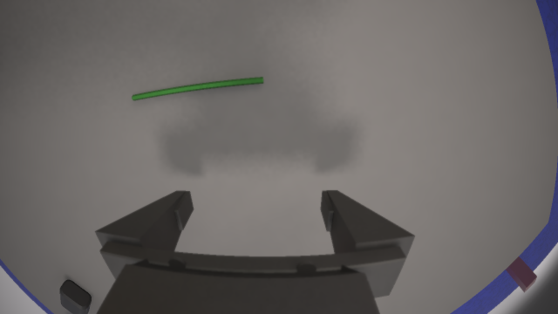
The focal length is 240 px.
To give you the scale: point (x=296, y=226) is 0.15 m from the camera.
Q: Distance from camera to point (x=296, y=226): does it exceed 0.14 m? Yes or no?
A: yes
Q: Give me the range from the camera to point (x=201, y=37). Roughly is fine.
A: 0.11 m
